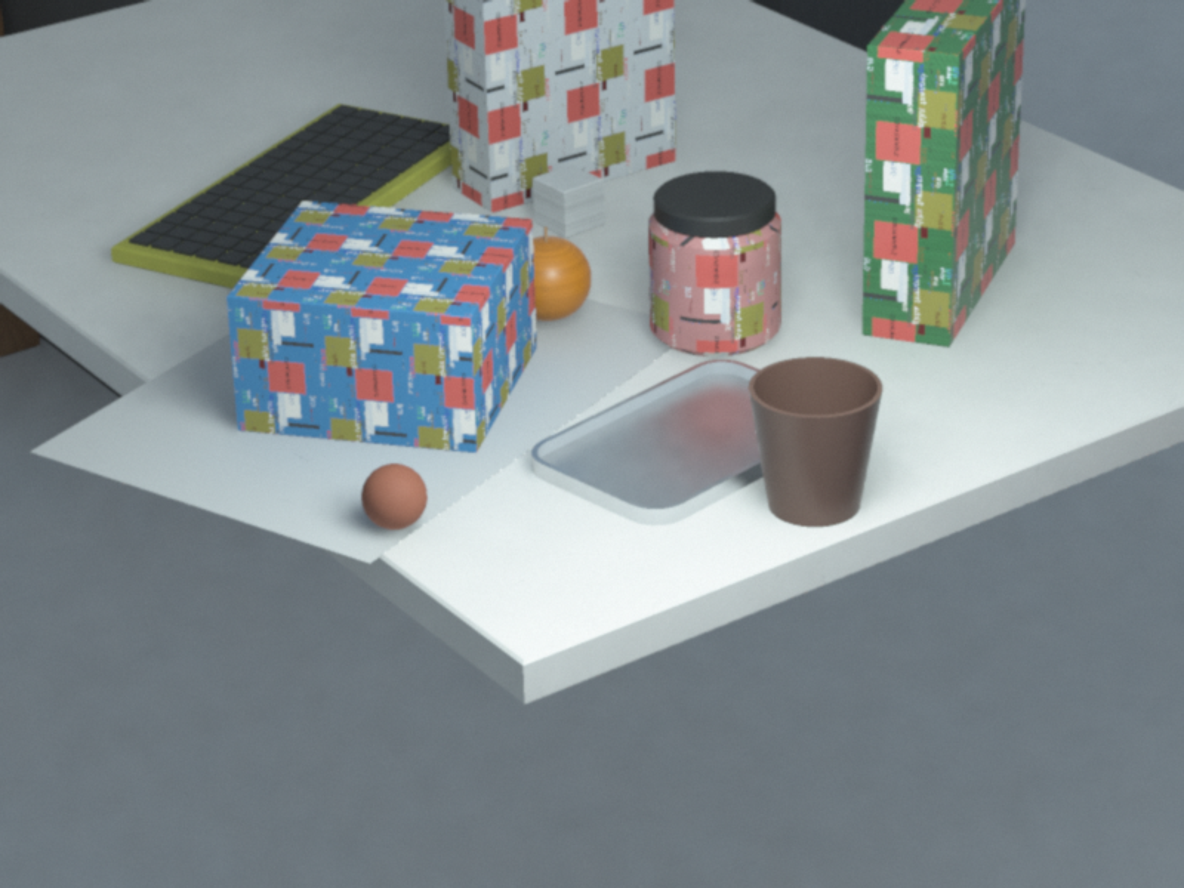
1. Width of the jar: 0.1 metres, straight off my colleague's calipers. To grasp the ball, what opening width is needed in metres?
The width across the ball works out to 0.04 metres.
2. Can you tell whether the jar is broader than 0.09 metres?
Yes
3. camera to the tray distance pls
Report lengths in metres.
Relative to the camera, the tray sits at a depth of 2.28 metres.
